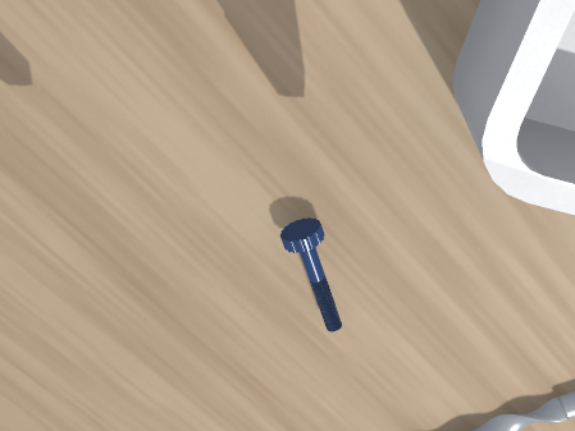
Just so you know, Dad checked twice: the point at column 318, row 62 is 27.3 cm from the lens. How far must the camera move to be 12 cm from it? 15.3 cm
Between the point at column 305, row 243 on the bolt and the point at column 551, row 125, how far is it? about 9.8 cm
